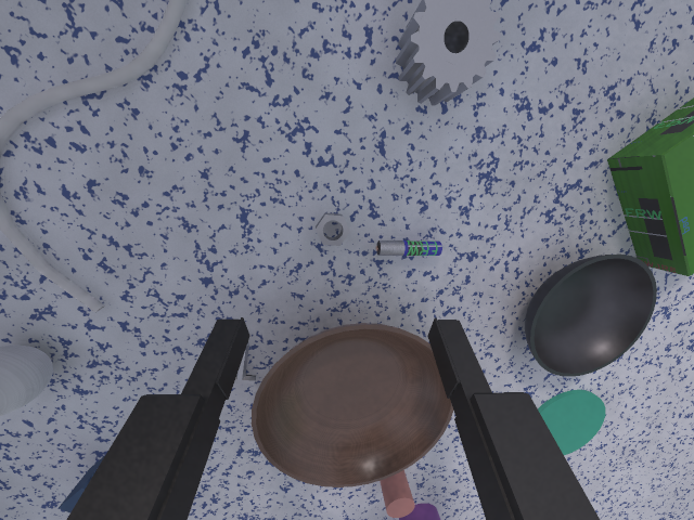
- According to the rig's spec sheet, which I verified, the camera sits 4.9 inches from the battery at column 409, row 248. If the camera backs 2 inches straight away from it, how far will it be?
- 6.9 inches.
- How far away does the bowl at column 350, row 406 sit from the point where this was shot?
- 6.1 inches.
